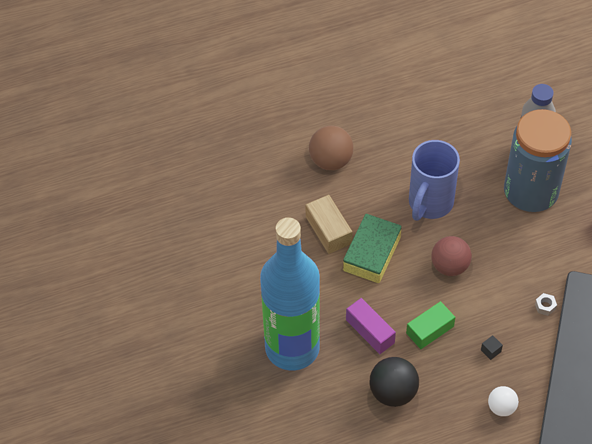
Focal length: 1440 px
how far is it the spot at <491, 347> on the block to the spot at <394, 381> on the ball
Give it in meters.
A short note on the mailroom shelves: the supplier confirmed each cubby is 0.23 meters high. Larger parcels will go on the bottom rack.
roughly 0.16 m

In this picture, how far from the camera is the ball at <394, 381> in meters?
I'd say 1.9 m.

